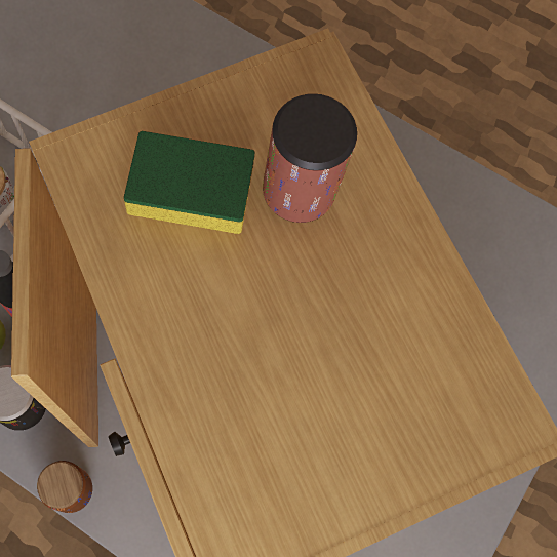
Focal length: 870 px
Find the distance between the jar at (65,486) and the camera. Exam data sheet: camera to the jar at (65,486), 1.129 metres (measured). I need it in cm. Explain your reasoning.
Depth ≈ 112.9 cm, as given
There's nothing to calculate: the depth is 112.9 cm.
